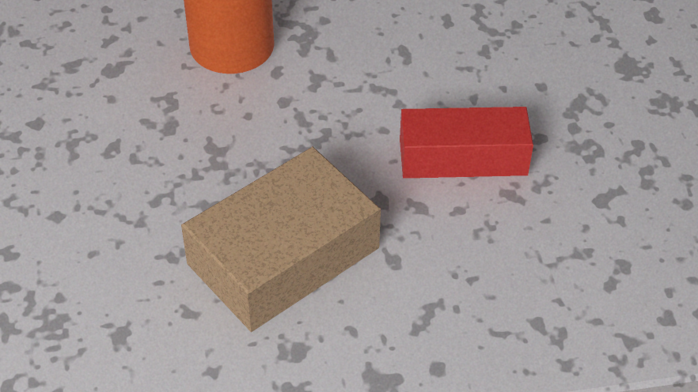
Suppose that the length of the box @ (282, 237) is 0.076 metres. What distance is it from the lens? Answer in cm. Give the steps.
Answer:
Physical size = 7.6 cm (your figure)
Opposite edges: (206, 284), (355, 186)
Size in pixels = √((355 - 206)² + (284 - 186)²) = 178 px
Focal length ≈ 1270 px
Distance from the camera = focal length · physical size / size in pixels = 1270 · 7.6 / 178 = 54.2 cm
